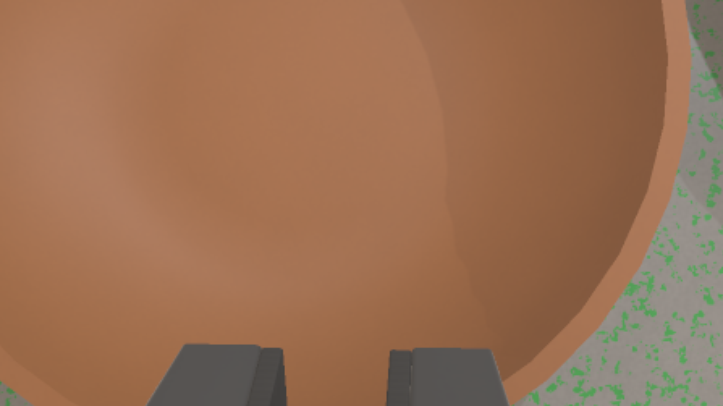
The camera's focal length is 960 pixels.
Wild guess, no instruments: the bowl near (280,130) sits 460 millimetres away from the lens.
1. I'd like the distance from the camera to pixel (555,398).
Somewhere near 146 millimetres.
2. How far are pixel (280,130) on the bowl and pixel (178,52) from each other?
Roughly 20 millimetres in a straight line.
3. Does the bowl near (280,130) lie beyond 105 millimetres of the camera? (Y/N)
Y.
